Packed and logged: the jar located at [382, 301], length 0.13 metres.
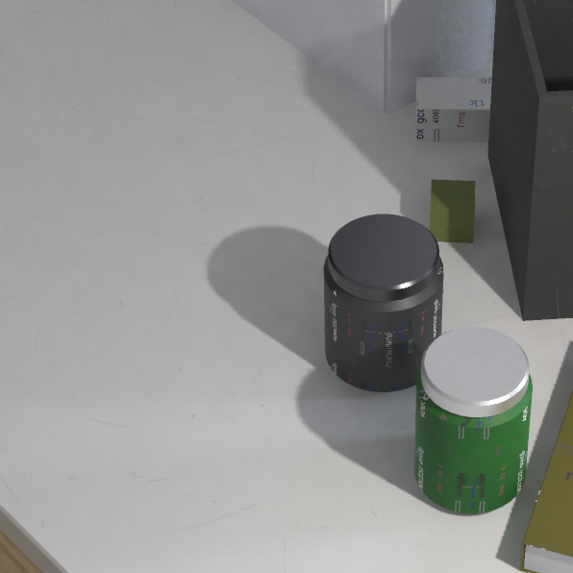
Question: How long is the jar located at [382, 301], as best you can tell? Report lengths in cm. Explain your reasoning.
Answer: Physical size = 13.0 cm (as stated)
There's nothing to calculate: the length is 13.0 cm.
